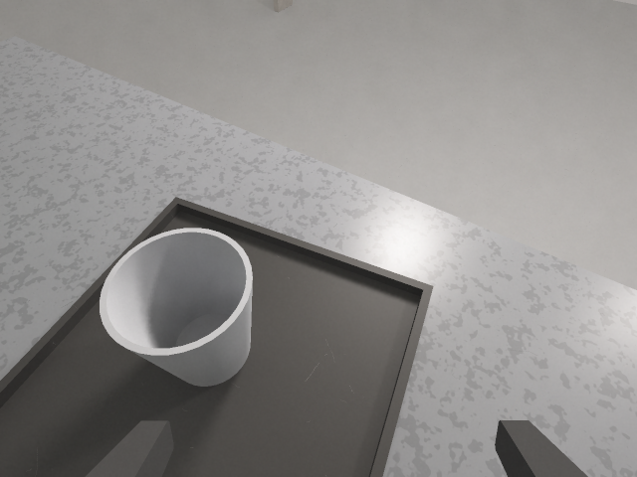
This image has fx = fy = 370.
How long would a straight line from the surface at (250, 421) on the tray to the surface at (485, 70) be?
About 2.78 meters apart.
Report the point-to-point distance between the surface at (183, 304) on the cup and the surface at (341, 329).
Straight line: 0.101 meters.
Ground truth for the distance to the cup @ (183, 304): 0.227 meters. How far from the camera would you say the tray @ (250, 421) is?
It's 0.206 meters away.
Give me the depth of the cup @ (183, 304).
That's 0.227 meters.
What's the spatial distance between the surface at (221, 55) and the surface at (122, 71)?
It comes to 0.632 meters.
